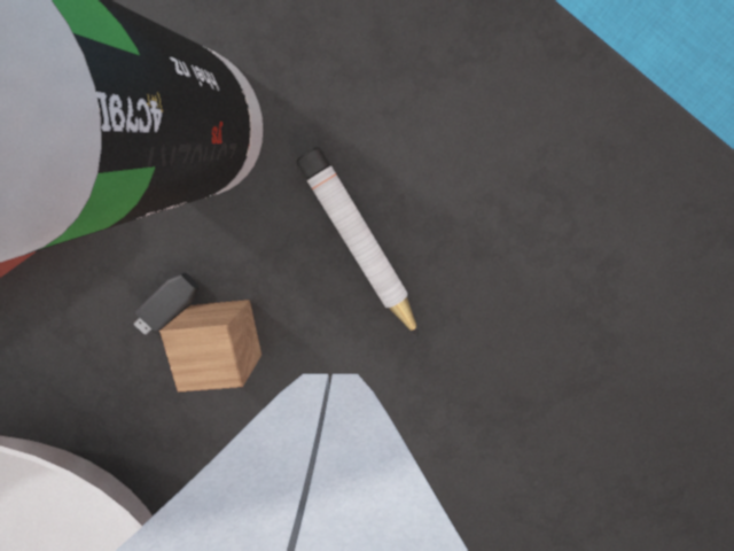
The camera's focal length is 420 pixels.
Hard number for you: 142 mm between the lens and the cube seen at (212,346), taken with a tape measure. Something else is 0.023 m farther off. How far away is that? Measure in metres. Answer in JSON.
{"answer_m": 0.165}
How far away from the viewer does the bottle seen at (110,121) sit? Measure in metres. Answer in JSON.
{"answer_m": 0.065}
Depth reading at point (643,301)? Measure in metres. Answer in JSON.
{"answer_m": 0.154}
